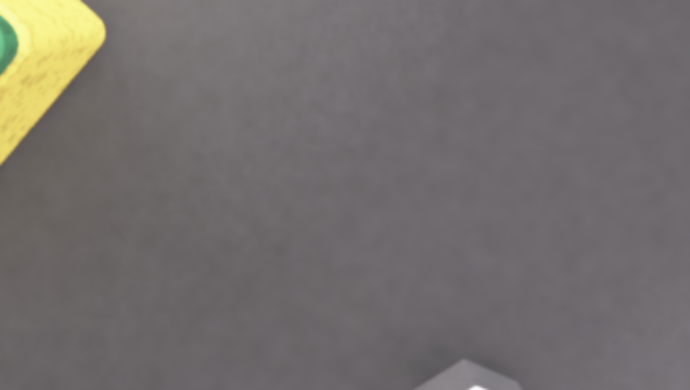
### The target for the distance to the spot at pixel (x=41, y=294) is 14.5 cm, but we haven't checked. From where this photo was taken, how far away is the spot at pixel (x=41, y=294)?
12.1 cm or so.

